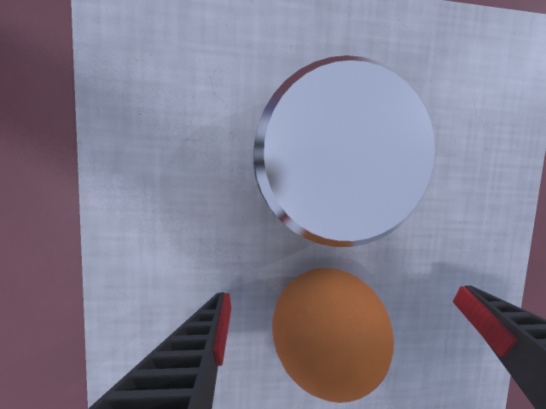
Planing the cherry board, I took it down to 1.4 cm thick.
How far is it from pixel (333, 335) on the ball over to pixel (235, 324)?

7.2 cm

